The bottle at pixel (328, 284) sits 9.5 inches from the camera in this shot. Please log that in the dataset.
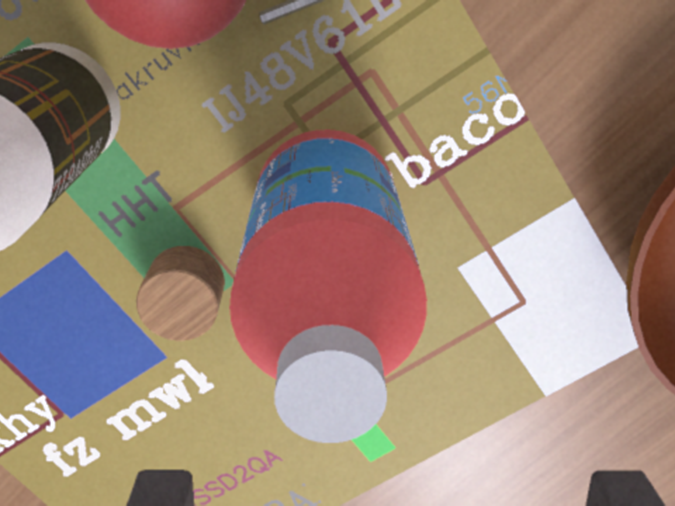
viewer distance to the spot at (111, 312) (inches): 16.4
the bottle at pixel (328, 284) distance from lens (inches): 9.5
